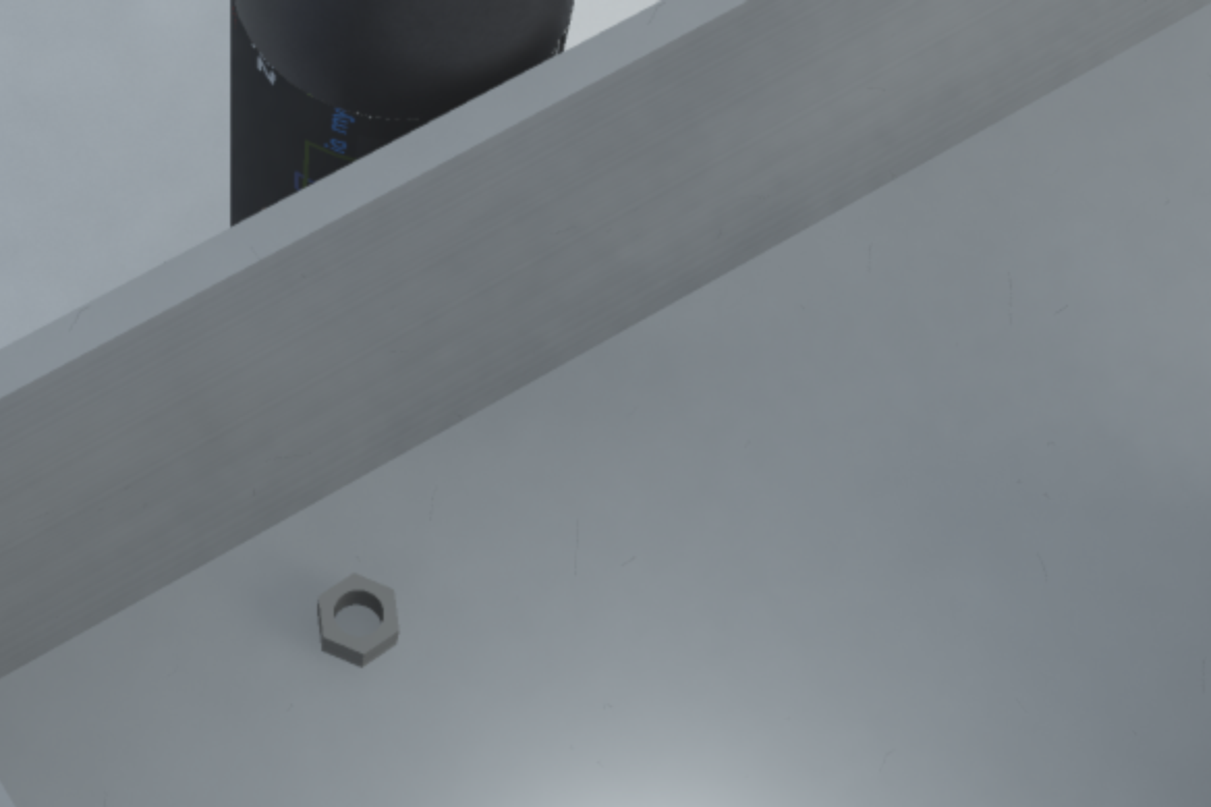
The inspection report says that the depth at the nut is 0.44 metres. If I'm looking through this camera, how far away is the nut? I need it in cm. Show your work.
Depth ≈ 44.0 cm (given)
There's nothing to calculate: the depth is 44.0 cm.
